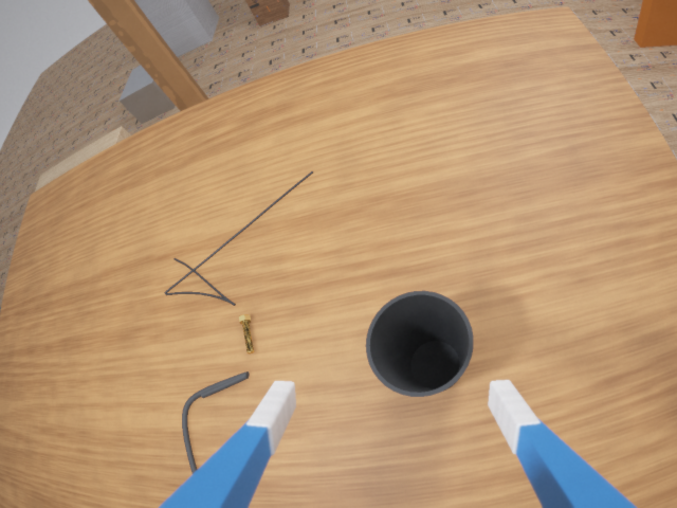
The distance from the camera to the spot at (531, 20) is 0.49m.
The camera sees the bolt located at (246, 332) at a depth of 0.42m.
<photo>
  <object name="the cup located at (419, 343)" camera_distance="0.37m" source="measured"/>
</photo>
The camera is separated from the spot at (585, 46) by 0.46m.
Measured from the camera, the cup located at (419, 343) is 0.37m away.
